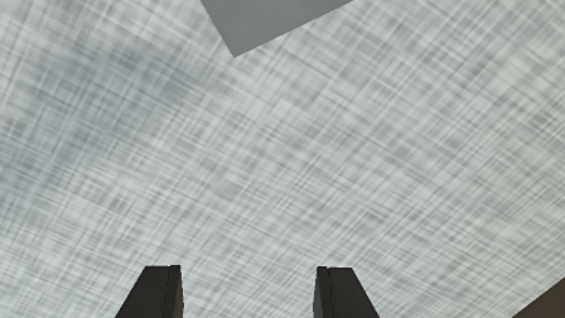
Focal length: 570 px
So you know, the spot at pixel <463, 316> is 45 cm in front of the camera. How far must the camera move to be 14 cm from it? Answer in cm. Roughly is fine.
31 cm

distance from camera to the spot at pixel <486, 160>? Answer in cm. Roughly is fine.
37 cm

